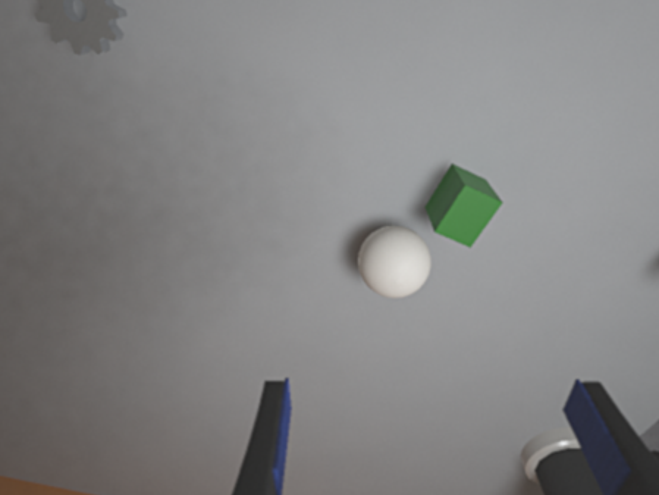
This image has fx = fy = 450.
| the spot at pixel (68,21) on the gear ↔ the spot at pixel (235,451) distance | 463 millimetres. |
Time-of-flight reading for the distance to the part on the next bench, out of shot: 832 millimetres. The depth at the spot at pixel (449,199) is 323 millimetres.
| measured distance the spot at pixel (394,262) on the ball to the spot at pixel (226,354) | 220 millimetres. |
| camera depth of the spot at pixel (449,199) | 323 millimetres. |
